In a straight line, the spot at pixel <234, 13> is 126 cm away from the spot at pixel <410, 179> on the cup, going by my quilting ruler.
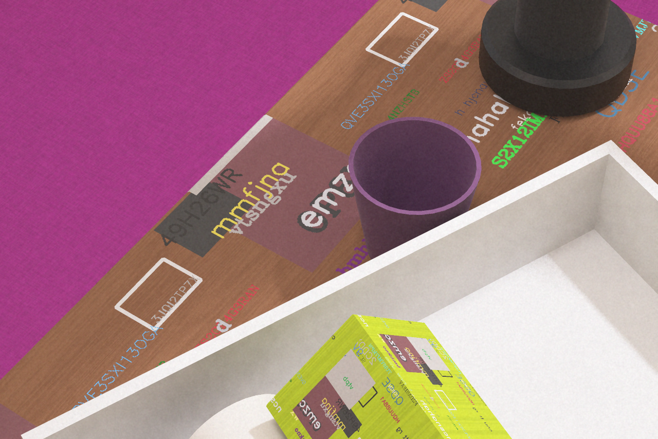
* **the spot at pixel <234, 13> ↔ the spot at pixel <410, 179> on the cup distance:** 126 cm.
